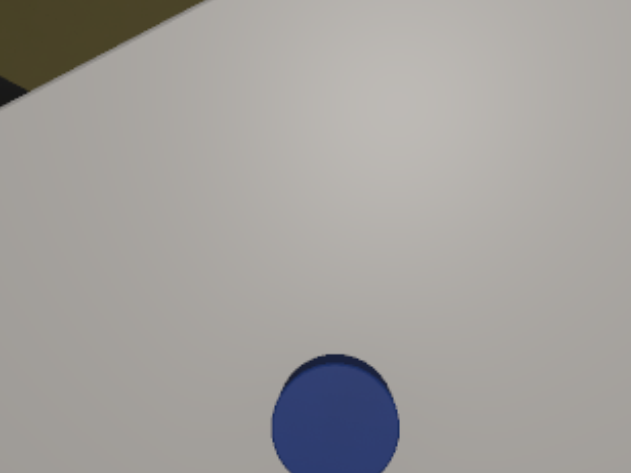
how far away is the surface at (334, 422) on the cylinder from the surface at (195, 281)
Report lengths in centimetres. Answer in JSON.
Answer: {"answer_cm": 7.6}
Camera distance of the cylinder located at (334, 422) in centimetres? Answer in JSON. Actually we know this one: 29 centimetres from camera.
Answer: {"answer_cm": 29}
